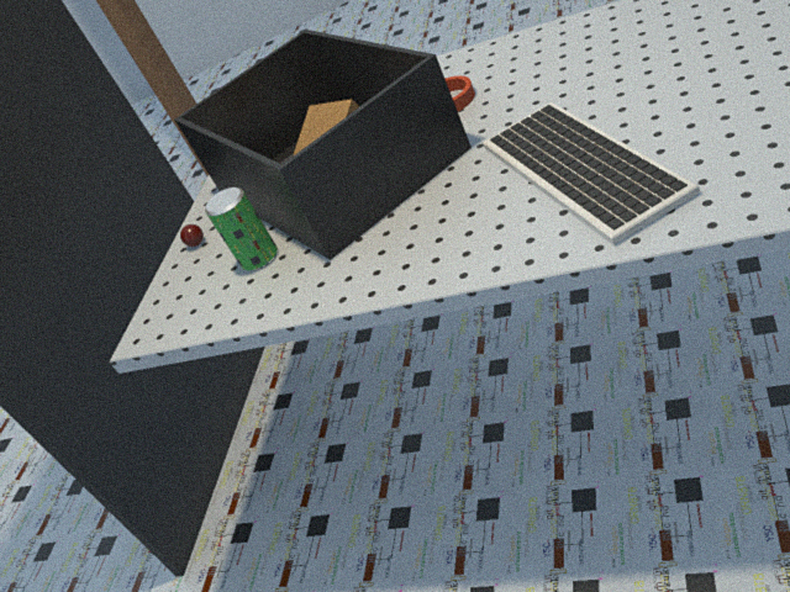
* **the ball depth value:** 142.6 cm
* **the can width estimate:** 6.4 cm
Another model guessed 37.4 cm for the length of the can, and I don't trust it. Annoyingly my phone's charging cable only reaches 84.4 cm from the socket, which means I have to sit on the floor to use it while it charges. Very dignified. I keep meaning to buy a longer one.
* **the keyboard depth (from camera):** 114.2 cm
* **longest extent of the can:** 13.4 cm
